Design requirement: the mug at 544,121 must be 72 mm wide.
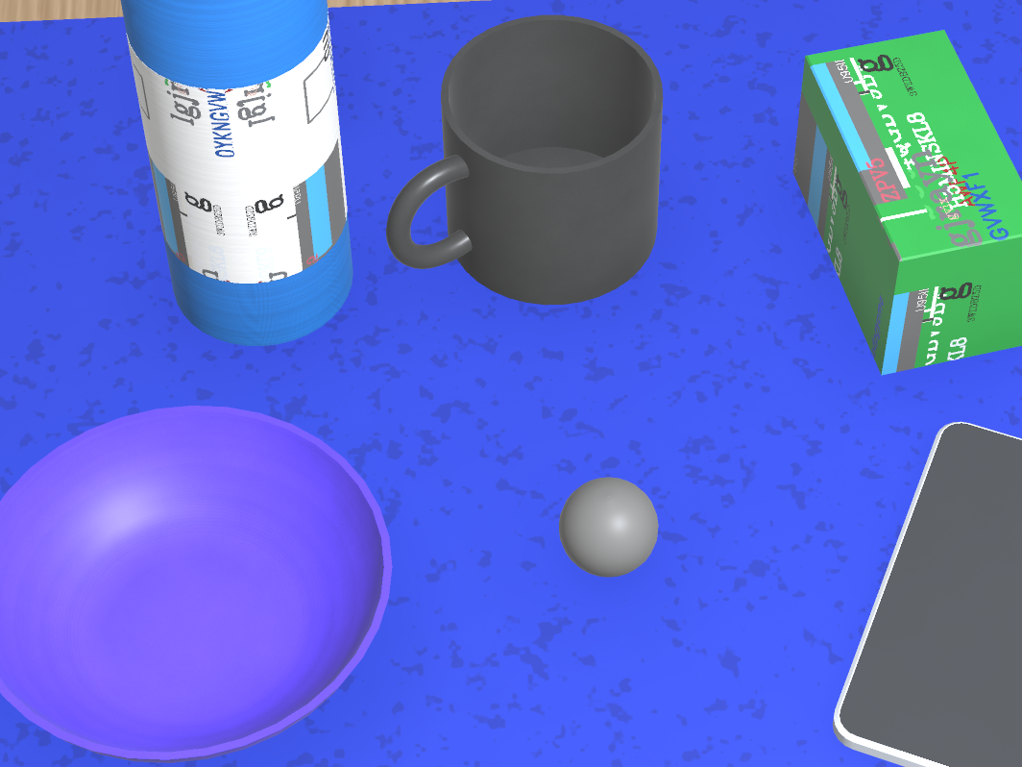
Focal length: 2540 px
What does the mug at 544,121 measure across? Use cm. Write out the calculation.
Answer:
Depth ~ 103.4 cm
Endpoints: (441, 124), (658, 192)
Apparent span = sqrt((658 - 441)**2 + (192 - 124)**2) = 227 px
True span = depth * apparent span / focal length = 103.4 * 227 / 2540 = 9.2 cm
